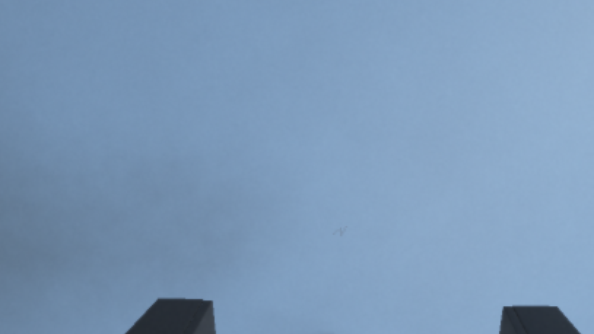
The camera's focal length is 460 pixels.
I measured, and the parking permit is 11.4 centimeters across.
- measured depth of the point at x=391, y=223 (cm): 18.6
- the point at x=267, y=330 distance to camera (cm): 20.9
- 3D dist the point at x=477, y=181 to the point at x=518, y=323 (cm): 9.9
